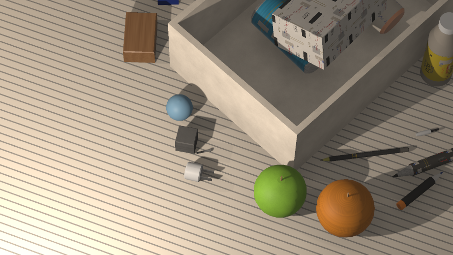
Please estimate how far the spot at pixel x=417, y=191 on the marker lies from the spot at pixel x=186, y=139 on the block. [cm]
35 cm
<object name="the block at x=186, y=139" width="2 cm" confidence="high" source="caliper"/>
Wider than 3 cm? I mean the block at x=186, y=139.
no
